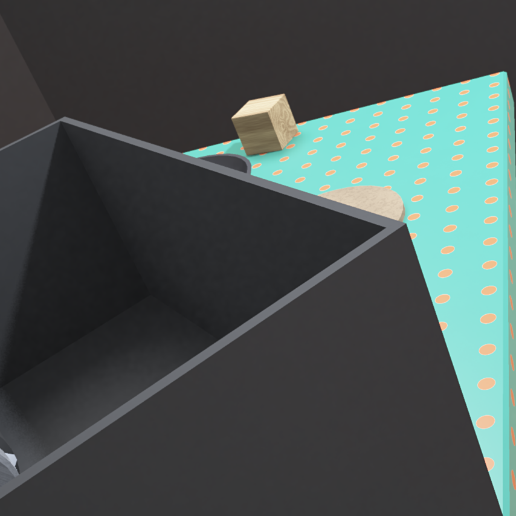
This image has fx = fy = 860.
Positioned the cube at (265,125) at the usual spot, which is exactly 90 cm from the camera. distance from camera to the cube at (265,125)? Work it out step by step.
Depth = 90.0 cm, as given
No estimate is needed, so the answer is 90.0 cm.
